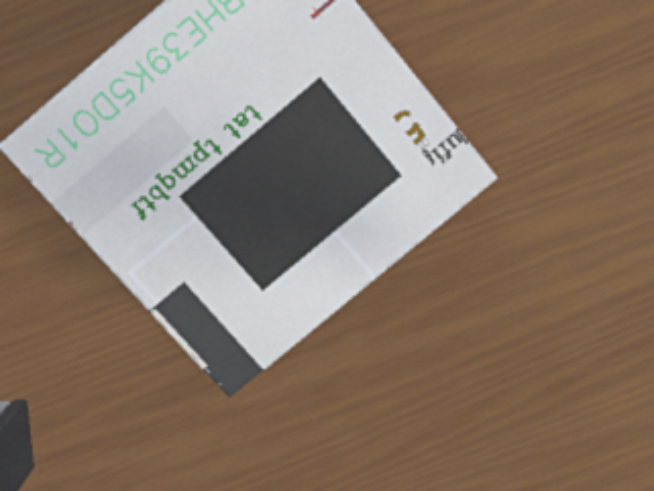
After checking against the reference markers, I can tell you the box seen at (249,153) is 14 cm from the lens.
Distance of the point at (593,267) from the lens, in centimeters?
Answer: 18.3 centimeters
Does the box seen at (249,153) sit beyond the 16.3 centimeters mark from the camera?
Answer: no
